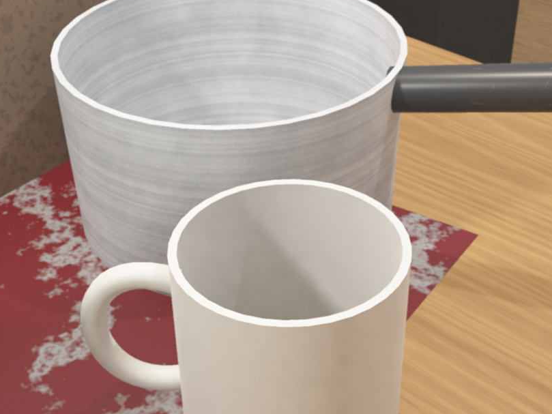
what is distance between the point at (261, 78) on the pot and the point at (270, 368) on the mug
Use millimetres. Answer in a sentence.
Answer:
In the real scene, the point at (261, 78) on the pot and the point at (270, 368) on the mug are separated by 278 mm, point to point.
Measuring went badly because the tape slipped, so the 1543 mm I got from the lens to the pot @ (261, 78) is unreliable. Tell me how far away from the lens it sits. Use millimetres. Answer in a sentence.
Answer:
The pot @ (261, 78) has a depth from the camera of 561 mm.
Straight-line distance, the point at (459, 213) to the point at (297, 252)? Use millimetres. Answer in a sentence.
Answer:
From the point at (459, 213) to the point at (297, 252) it is 146 mm.
